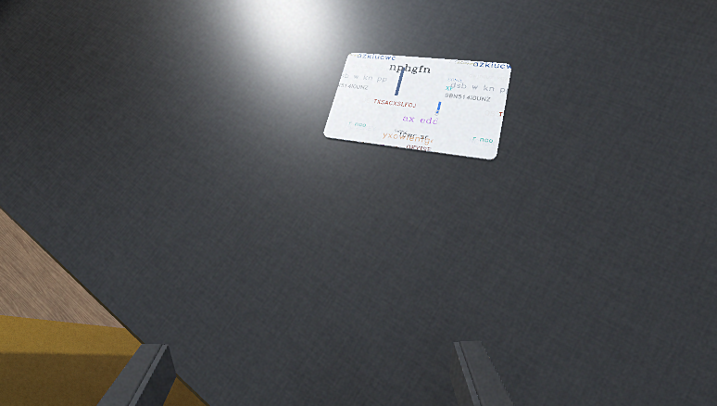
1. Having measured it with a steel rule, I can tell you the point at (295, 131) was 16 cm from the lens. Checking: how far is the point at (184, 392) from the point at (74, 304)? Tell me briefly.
I get 43.2 cm.
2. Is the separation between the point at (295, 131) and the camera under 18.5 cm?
yes
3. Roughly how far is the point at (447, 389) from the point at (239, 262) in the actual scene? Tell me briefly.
Straight line: 8 cm.
